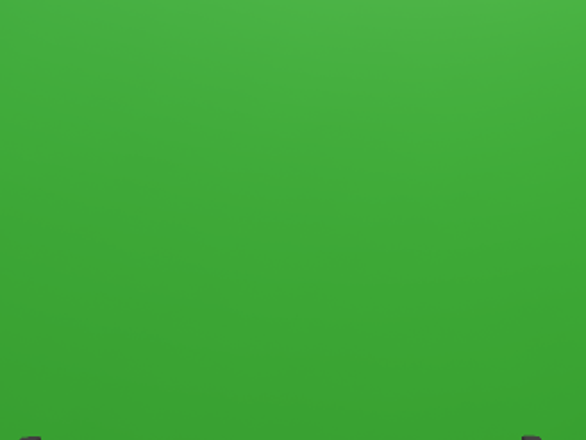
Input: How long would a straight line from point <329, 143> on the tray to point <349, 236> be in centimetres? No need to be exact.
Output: 3 cm.
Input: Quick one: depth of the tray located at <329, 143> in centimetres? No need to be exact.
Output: 27 cm.
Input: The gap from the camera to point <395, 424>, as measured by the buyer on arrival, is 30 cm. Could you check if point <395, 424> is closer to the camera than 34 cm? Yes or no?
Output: Yes.
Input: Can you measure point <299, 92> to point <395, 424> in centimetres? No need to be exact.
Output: 11 cm.
